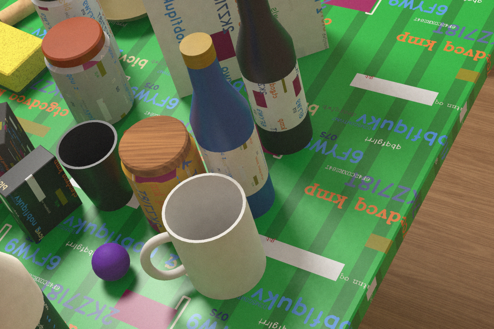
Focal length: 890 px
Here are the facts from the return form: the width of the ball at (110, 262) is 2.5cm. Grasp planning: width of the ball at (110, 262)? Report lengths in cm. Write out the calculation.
Actual size = 2.5 cm (from the question)
No estimate is needed, so the answer is 2.5 cm.
